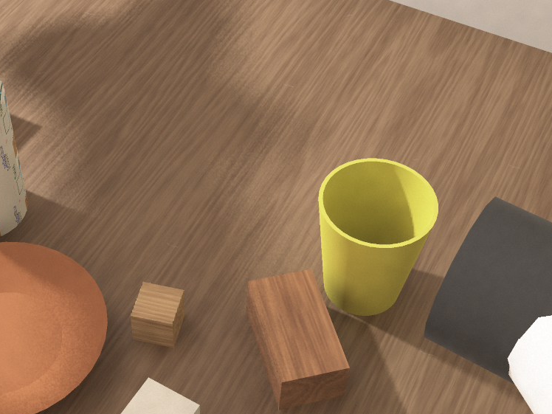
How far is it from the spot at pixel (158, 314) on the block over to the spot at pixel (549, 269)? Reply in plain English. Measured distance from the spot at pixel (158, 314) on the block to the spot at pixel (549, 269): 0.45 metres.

Measured point to point, the spot at pixel (158, 314) on the block and the spot at pixel (549, 269) are 0.45 metres apart.

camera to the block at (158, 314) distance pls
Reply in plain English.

The distance from the camera to the block at (158, 314) is 0.95 metres.

